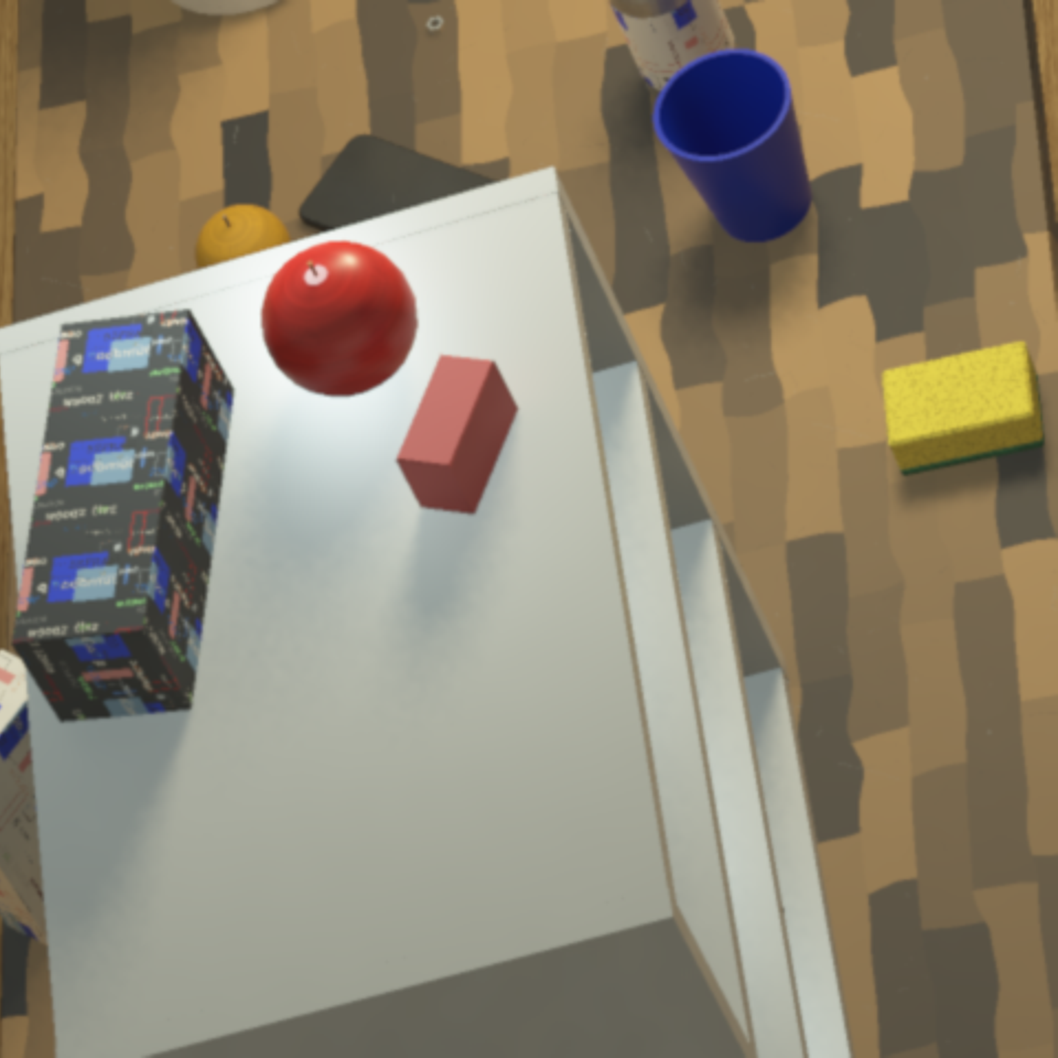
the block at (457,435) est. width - 0.05 m
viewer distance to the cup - 3.87 m
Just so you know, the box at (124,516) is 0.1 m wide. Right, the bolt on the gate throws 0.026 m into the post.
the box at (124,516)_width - 0.1 m
